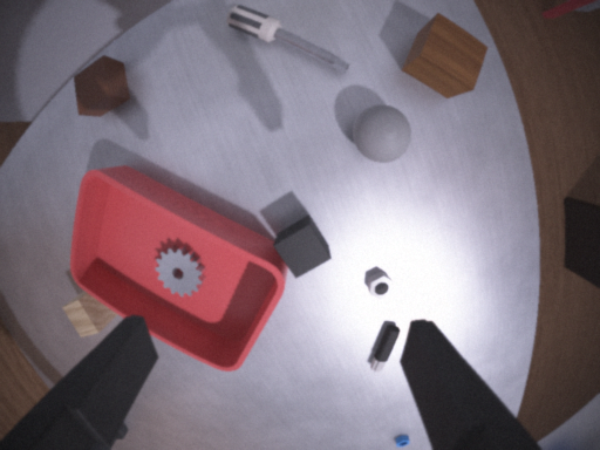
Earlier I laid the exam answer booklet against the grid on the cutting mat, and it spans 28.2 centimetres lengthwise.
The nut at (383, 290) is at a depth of 21.9 centimetres.
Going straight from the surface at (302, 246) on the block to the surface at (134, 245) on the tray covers 15.6 centimetres.
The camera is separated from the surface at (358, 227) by 20.9 centimetres.
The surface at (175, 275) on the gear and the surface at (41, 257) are 21.7 centimetres apart.
